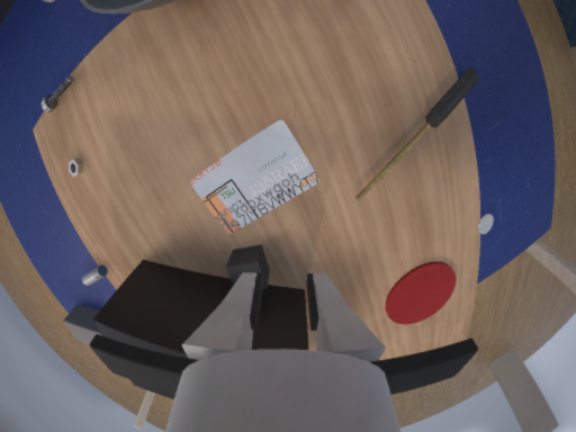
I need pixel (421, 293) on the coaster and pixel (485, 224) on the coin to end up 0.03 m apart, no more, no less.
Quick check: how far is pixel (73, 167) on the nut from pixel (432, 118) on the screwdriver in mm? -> I'd say 320 millimetres.
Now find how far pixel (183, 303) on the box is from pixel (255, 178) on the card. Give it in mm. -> 114 millimetres or so.
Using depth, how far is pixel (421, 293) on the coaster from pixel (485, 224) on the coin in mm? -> Around 100 millimetres, point to point.
